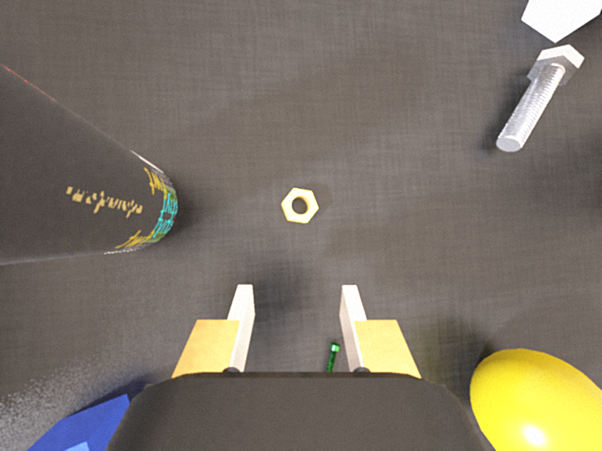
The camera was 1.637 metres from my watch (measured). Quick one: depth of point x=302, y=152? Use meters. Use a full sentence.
The camera sees point x=302, y=152 at a depth of 0.174 metres.

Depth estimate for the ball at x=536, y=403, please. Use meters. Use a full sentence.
The camera sees the ball at x=536, y=403 at a depth of 0.135 metres.

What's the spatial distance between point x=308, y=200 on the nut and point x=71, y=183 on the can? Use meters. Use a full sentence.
A straight line from point x=308, y=200 on the nut to point x=71, y=183 on the can would be 0.116 metres long.

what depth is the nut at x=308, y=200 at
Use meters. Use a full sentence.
Seen from the camera, the nut at x=308, y=200 lies at a depth of 0.165 metres.

